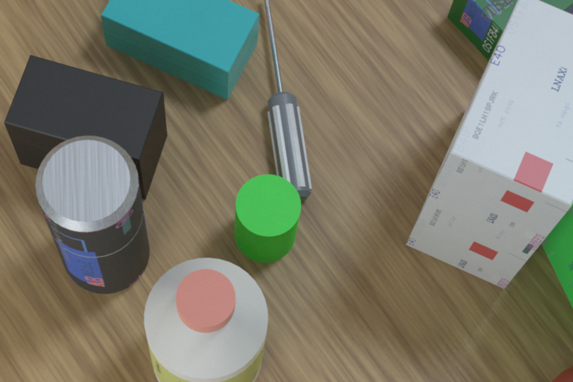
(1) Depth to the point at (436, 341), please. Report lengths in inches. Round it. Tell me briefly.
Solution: Close to 31in.
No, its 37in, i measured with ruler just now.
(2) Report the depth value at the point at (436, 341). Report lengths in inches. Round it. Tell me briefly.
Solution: That's 37in.
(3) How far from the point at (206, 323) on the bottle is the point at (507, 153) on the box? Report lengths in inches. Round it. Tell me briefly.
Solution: 8in
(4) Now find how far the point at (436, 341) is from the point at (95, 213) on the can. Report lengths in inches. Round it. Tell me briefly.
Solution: It comes to 11in.
